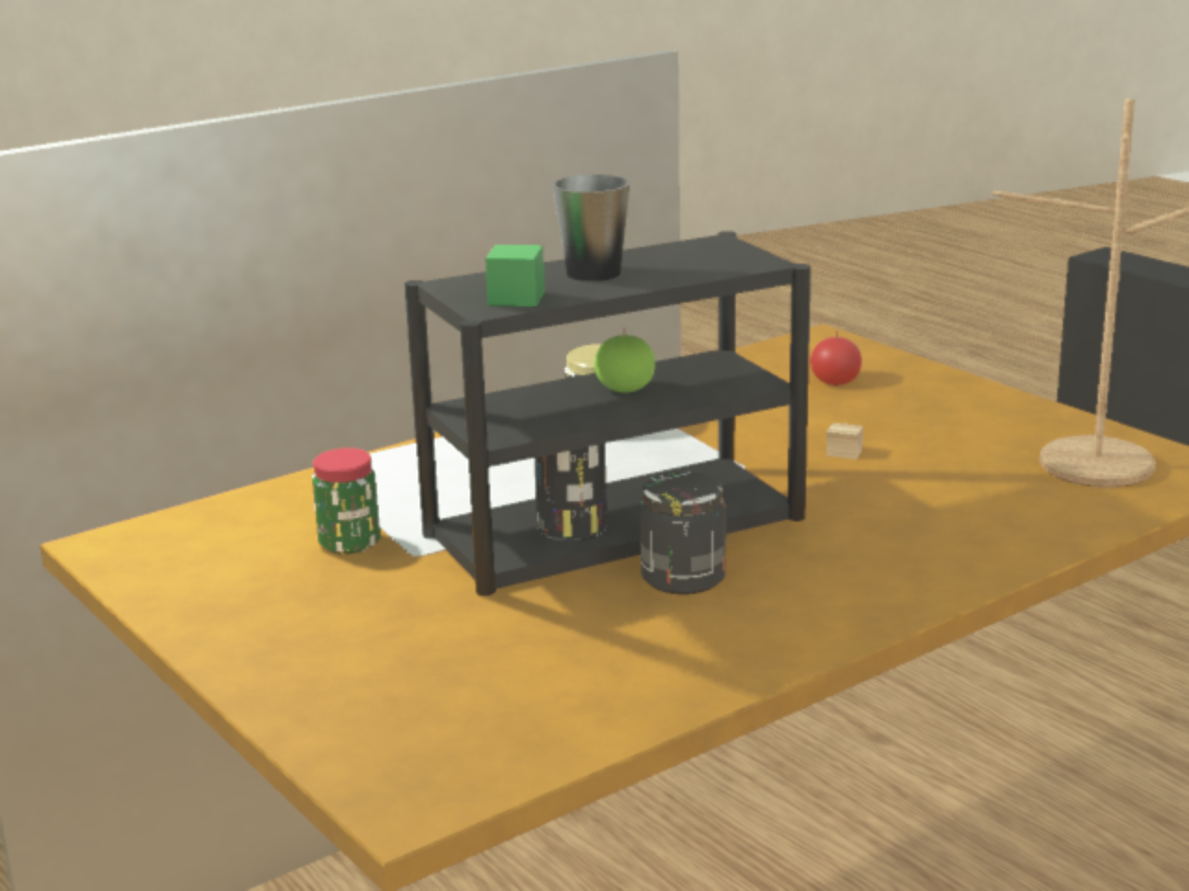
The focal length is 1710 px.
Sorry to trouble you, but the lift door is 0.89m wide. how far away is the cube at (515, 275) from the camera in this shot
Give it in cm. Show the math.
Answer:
Real span ≈ 5.3 cm
Opposite edges: (487, 275), (543, 275)
Apparent span = 543 − 487 = 56 px
Depth = focal length × real span / apparent span = 1710 × 5.3 / 56 = 161.8 cm
